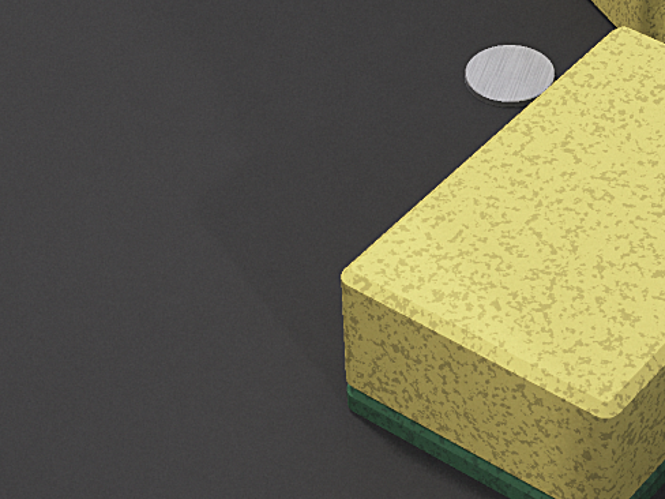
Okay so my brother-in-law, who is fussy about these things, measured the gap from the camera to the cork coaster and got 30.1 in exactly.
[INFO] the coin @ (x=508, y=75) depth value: 22.1 in
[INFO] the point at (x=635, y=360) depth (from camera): 17.6 in
